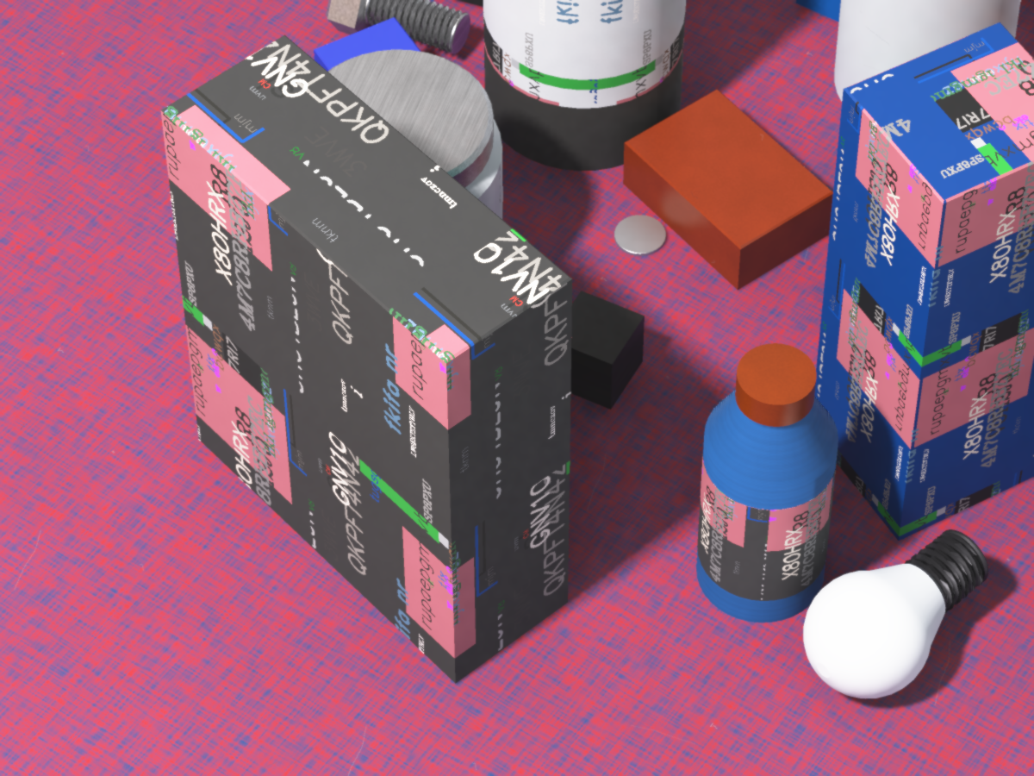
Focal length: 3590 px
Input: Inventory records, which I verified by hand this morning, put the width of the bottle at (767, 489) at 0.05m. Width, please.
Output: 0.05m
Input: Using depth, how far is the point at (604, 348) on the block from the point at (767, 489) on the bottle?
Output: Straight line: 0.14m.
